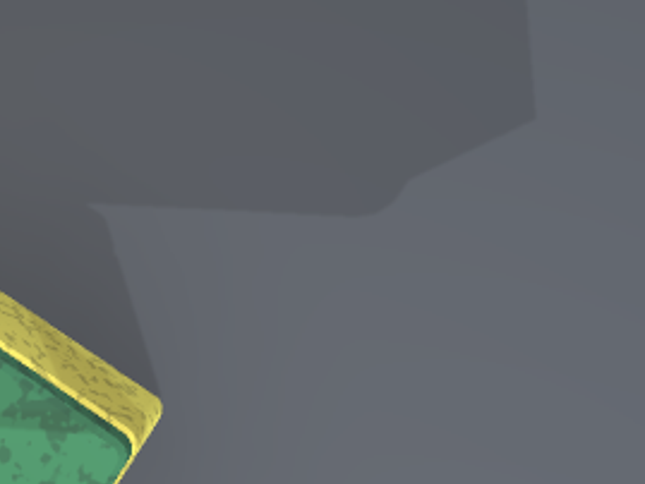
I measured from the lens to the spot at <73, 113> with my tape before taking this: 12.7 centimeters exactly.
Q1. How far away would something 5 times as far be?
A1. 63.5 centimeters.

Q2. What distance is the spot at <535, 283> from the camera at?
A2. Approx. 12.9 centimeters.

